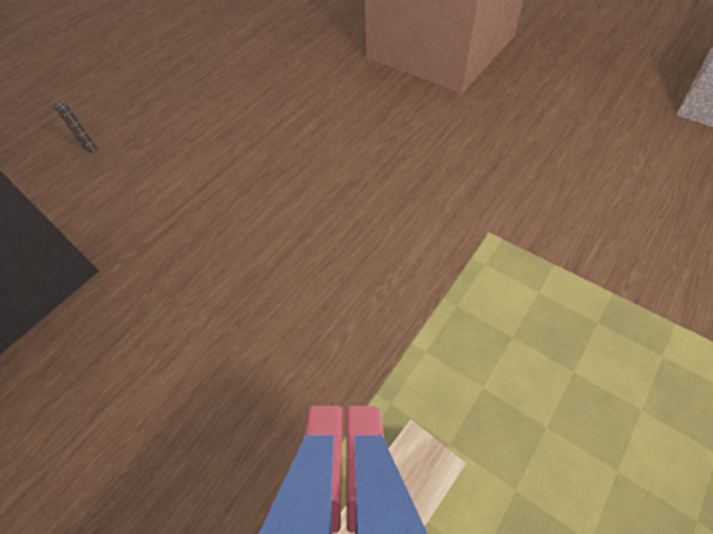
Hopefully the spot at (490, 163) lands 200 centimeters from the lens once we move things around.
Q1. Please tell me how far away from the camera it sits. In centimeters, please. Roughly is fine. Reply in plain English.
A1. Roughly 166 centimeters from the viewpoint.

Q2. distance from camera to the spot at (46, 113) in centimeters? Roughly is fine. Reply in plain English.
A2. 194 centimeters, roughly.

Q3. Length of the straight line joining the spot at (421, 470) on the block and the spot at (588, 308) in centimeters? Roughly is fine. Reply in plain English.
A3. Around 23 centimeters.

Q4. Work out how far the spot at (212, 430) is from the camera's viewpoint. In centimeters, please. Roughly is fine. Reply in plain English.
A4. 118 centimeters or so.

